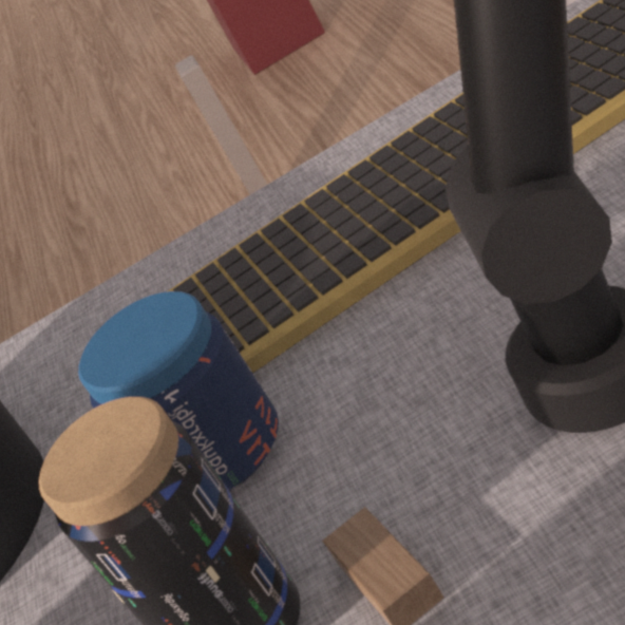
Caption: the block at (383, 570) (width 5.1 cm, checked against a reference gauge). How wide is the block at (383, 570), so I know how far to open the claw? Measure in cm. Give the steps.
True size = 5.1 cm (given)
No estimate is needed, so the answer is 5.1 cm.
